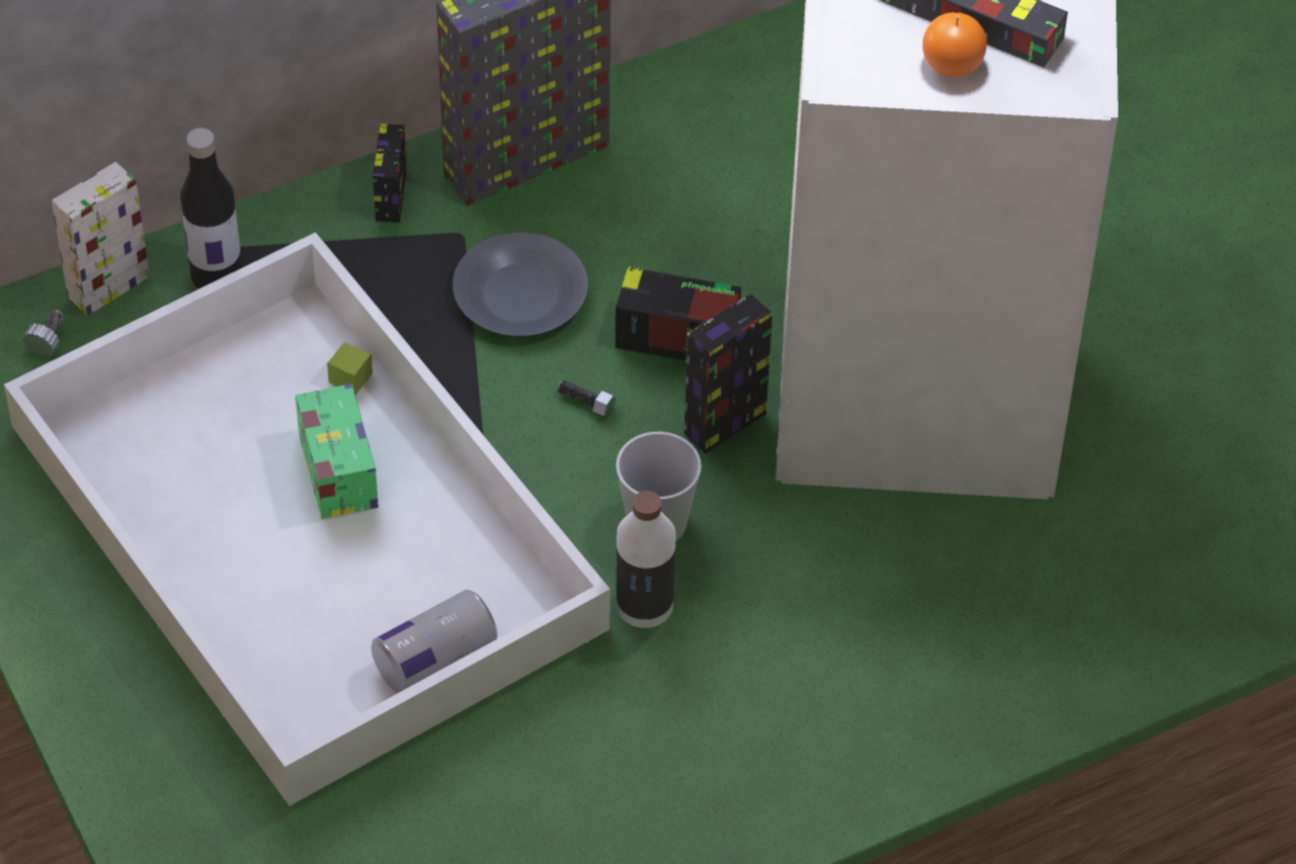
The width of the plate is 15 centimeters.
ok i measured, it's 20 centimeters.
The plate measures 20 centimeters across.
